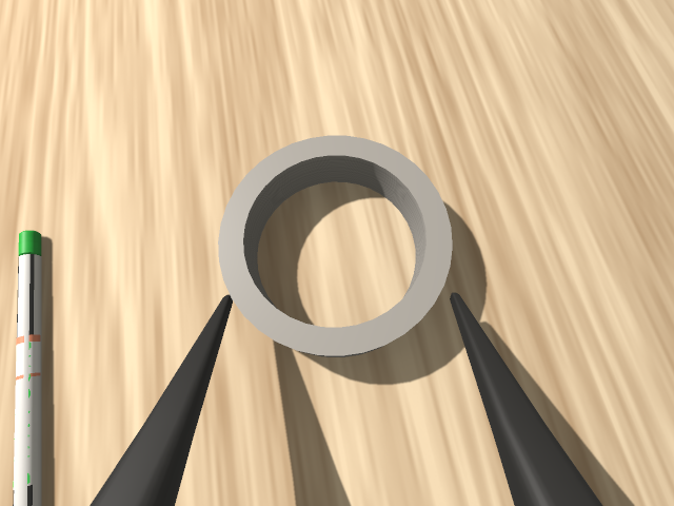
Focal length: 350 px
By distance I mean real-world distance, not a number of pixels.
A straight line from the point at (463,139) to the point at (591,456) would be 152 mm long.
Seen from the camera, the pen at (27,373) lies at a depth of 148 mm.
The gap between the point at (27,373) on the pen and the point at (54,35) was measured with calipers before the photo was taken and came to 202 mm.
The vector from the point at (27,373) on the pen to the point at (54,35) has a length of 202 mm.
